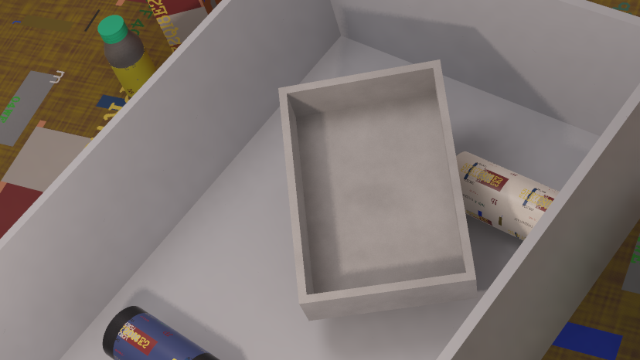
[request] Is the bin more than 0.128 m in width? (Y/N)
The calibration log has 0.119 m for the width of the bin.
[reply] N
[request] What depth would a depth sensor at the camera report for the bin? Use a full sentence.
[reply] The distance between the lens and the bin is 0.776 m.
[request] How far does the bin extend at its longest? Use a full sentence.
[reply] The longest visible dimension of the bin is 0.174 m.
